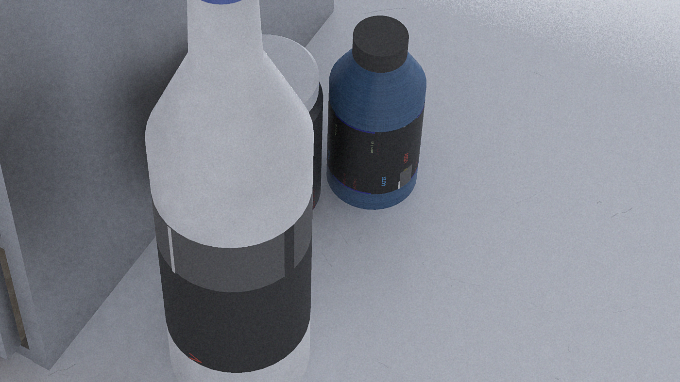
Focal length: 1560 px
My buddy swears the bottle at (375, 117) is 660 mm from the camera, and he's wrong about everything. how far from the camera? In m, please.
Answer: 0.845 meters
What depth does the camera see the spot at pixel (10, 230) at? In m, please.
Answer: 0.741 meters
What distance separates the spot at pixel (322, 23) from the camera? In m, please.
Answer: 0.998 meters
